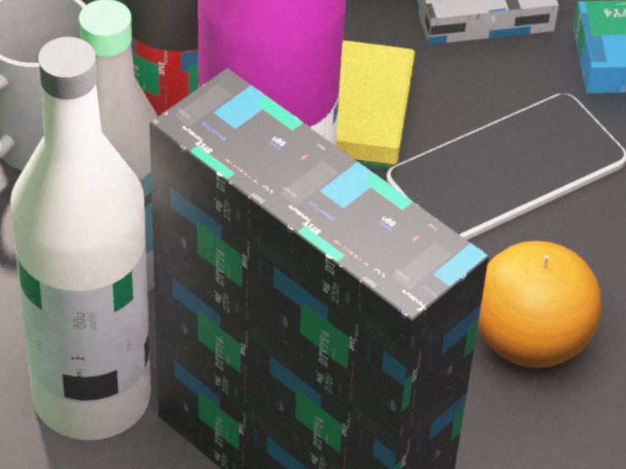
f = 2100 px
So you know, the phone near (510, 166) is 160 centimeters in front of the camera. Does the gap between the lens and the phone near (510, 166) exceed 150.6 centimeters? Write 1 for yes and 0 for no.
1
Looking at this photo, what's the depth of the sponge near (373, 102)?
161.1 centimeters
